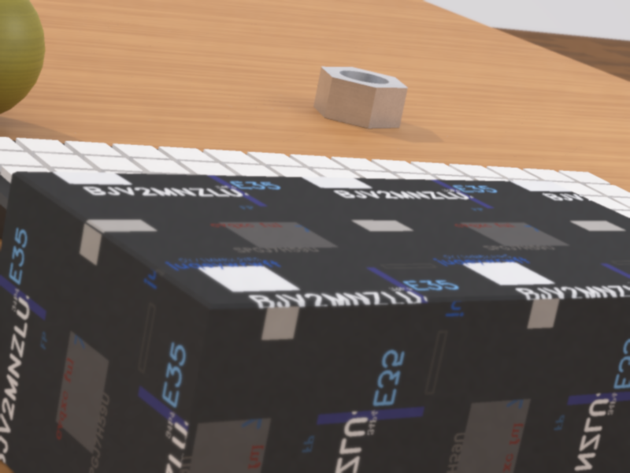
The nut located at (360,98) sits 883 mm from the camera.
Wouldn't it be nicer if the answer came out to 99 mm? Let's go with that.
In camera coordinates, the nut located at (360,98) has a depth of 883 mm.
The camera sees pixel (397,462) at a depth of 406 mm.
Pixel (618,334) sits 434 mm from the camera.
